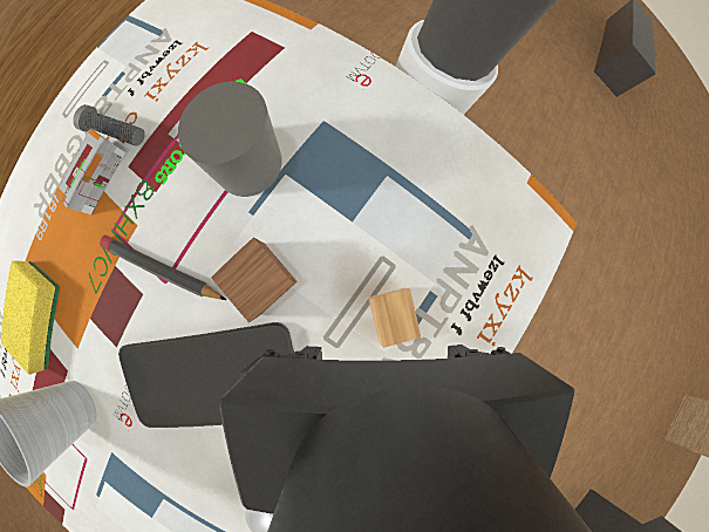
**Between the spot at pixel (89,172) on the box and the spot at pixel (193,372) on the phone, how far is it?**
About 7 in.

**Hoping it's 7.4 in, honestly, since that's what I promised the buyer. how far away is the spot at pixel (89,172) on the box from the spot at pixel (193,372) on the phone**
About 7 in.

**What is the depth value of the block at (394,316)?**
About 8.1 in.

